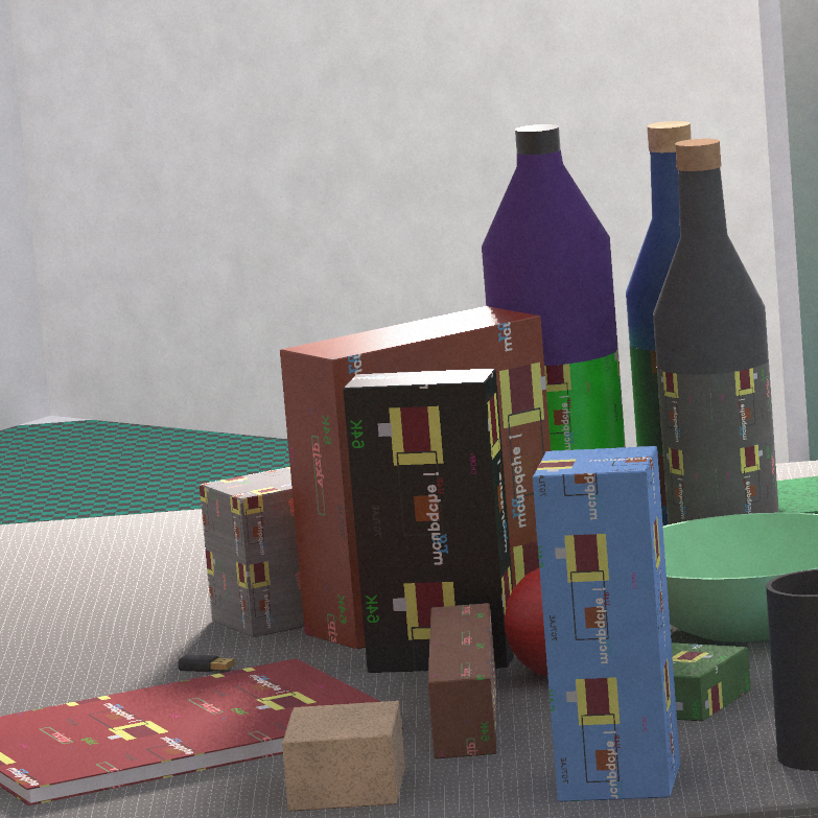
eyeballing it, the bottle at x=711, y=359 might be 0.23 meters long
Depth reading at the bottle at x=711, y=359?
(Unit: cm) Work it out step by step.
Physical size: about 25.4 cm
Opposite edges: (697, 139), (723, 515)
Size in the image = sqrt((723 - 697)^2 + (515 - 139)^2) = 377 px
Focal length: about 4720 px
Depth = focal length * physical size / size in the image = 4720 * 25.4 / 377 = 318.0 cm
